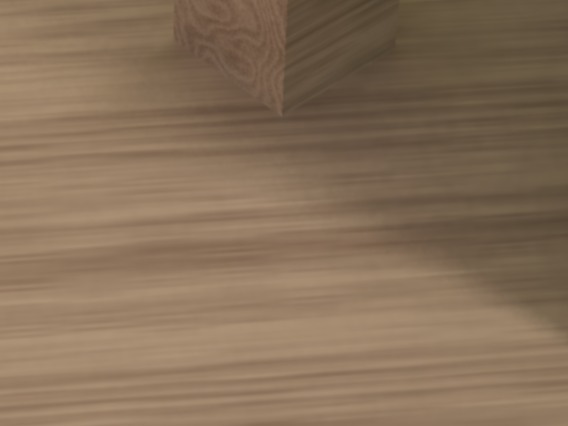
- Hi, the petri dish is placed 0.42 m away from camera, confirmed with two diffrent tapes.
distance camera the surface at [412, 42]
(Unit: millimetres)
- 513 mm
